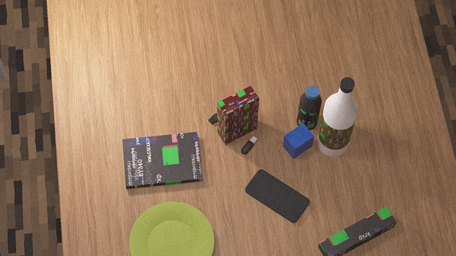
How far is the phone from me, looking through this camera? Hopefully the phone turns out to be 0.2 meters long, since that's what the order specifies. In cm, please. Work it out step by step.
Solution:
True span ≈ 14.4 cm
Endpoints: (252, 179), (303, 212)
Apparent span = √((303 - 252)² + (212 - 179)²) = 61 px
Focal length ≈ 940 px
Depth = focal length × true span / apparent span = 940 × 14.4 / 61 = 221.9 cm
